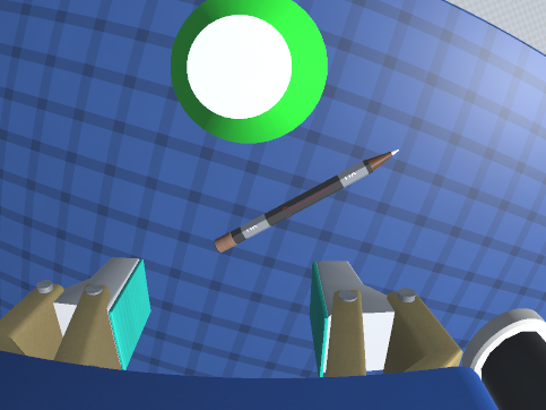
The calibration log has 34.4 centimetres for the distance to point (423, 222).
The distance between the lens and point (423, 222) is 34.4 centimetres.
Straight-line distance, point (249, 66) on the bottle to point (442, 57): 22.8 centimetres.
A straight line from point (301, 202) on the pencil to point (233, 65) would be 19.9 centimetres long.
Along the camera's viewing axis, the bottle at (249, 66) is 13.4 centimetres out.
